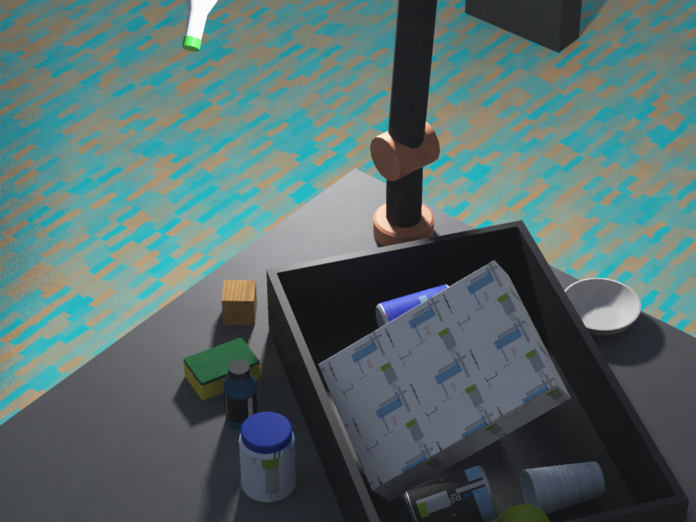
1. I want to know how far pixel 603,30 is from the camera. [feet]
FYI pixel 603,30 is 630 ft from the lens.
It looks closer to 14.9 ft, so I'd double-check that 630 ft.
